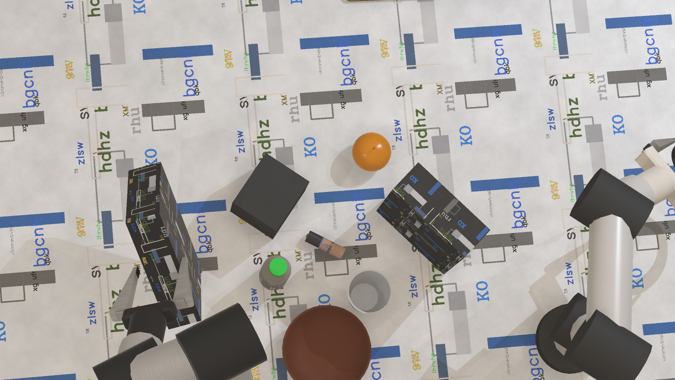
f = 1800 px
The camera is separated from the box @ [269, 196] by 3.06 m.
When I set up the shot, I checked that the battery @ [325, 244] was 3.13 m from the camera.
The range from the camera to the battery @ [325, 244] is 3.13 m.
